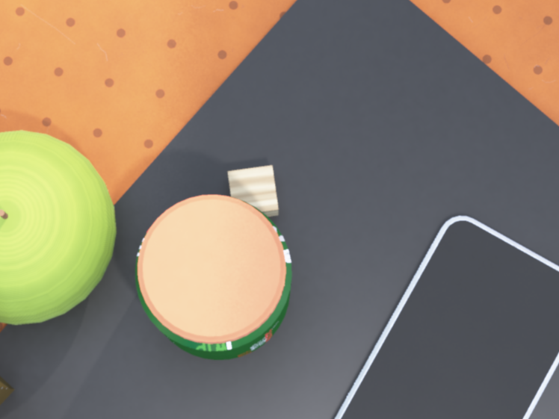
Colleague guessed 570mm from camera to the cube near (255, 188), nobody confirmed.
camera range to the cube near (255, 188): 737mm.
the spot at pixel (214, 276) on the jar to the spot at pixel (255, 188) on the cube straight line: 93mm.
